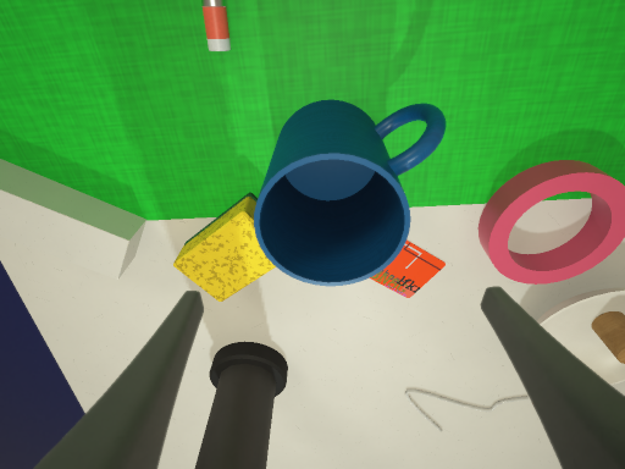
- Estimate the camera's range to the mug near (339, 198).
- Approximately 11.4 inches
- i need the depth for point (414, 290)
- Approximately 13.7 inches
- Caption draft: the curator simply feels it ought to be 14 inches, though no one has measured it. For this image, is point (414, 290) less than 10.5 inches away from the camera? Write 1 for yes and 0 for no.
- 0
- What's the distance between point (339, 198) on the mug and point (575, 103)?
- Approximately 7.1 inches
